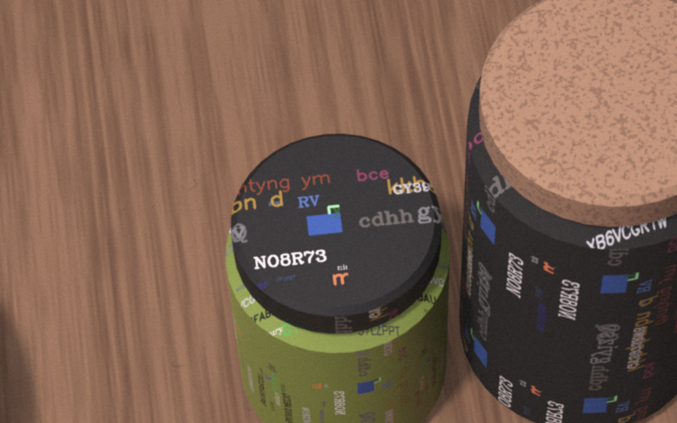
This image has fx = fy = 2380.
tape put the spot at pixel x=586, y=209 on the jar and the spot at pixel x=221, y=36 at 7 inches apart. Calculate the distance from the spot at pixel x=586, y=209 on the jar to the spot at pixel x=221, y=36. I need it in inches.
7 inches
